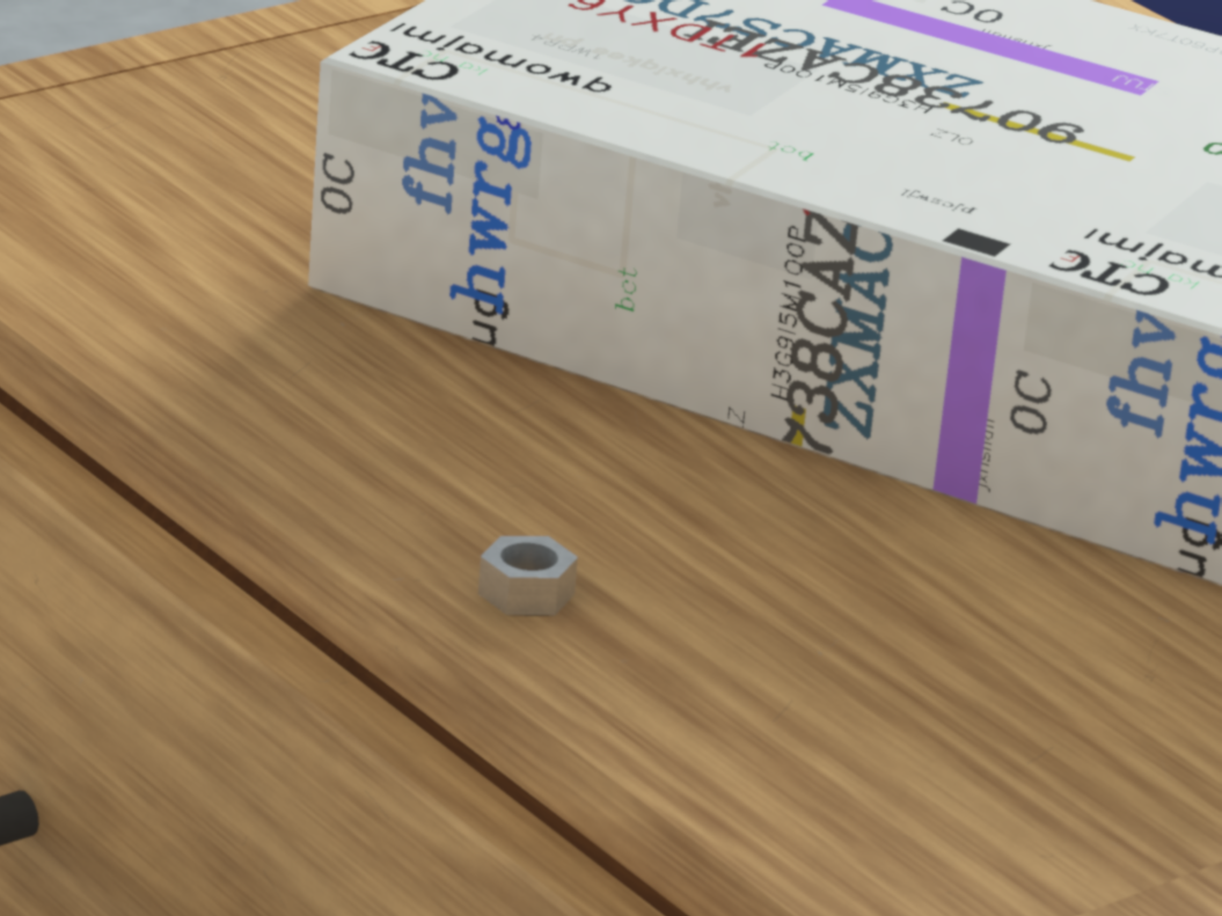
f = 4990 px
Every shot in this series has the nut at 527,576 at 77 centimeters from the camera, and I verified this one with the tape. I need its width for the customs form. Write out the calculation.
Distance = 77.0 cm (from the question)
Edge pixels: (480, 576), (575, 576)
Size in pixels = 575 − 480 = 95 px
Actual size = distance × size in pixels / focal length = 77.0 × 95 / 4990 = 1.5 cm
